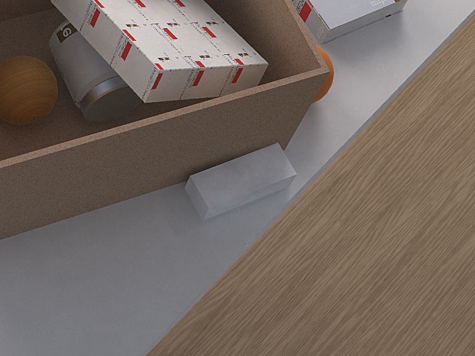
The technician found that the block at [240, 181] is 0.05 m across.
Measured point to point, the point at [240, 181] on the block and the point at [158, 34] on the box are 0.2 m apart.
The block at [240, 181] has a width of 0.05 m.
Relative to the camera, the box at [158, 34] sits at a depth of 1.41 m.
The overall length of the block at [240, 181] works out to 0.12 m.
